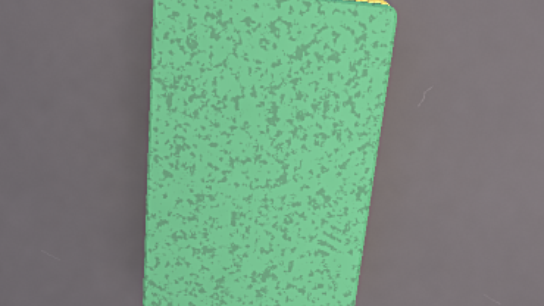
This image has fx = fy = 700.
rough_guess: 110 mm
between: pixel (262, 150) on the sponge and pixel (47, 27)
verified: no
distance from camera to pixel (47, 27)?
246 mm
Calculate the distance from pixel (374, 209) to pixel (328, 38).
73 mm
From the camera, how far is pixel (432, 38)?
239 mm
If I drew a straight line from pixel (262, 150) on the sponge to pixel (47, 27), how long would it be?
87 mm
